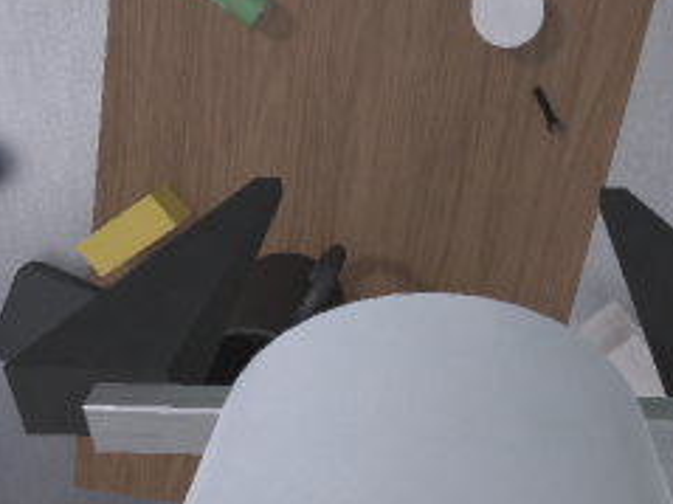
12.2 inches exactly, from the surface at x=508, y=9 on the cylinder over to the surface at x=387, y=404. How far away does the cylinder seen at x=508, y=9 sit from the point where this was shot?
13.1 inches

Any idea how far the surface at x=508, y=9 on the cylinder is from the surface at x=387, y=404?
12.2 inches

